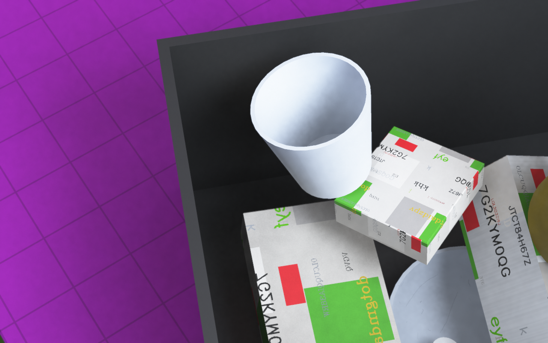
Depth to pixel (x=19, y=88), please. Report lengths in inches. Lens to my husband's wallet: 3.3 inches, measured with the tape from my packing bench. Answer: ~34.9 inches
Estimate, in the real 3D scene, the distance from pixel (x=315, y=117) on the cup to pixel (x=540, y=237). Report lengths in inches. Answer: ~7.2 inches
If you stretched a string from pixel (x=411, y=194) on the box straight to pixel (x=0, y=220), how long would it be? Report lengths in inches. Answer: ~15.2 inches
